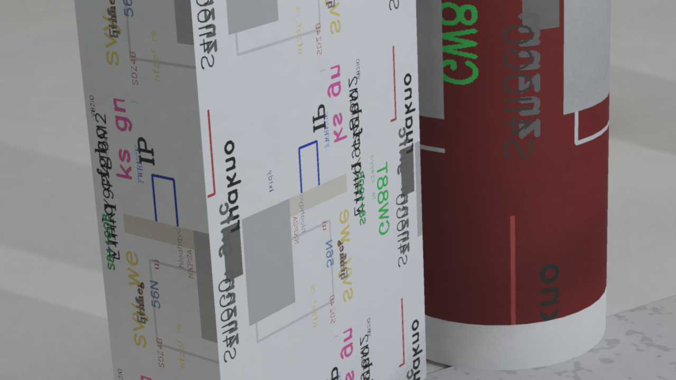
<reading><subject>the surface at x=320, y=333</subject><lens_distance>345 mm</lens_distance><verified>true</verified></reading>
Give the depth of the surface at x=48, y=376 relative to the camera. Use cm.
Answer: 42.2 cm from the camera.
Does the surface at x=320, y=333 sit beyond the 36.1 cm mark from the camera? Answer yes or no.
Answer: No.
